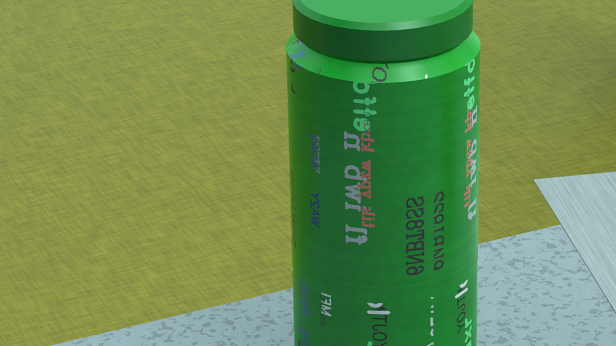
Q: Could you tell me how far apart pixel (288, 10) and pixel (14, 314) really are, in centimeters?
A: The Euclidean distance from pixel (288, 10) to pixel (14, 314) measures 90.9 centimetres.
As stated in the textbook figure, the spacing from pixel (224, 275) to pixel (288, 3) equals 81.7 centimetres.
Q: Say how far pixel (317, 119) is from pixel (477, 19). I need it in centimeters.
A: From pixel (317, 119) to pixel (477, 19) it is 226.9 centimetres.
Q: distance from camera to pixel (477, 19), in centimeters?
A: Seen from the camera, pixel (477, 19) lies at a depth of 300.4 centimetres.
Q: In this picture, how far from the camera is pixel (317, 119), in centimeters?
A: The z-distance from the camera to pixel (317, 119) is 75.5 centimetres.
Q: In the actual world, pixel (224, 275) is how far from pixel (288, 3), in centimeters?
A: A straight line from pixel (224, 275) to pixel (288, 3) would be 81.7 centimetres long.
